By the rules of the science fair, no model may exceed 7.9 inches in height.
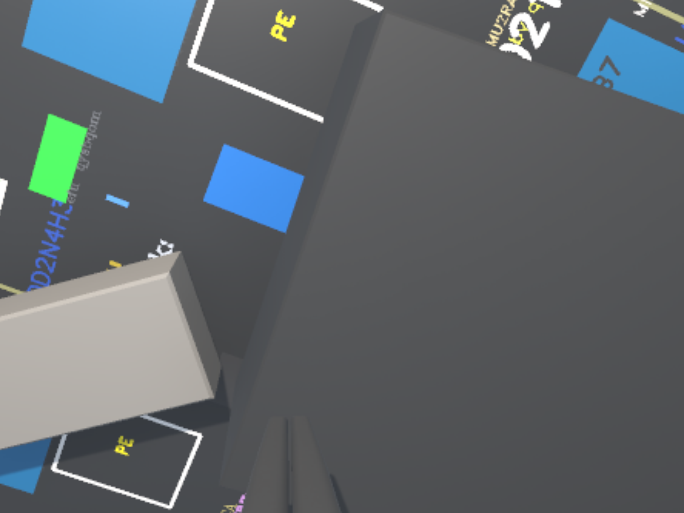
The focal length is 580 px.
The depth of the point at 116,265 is 8 inches.
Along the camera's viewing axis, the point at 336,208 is 6 inches out.
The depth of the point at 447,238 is 6 inches.
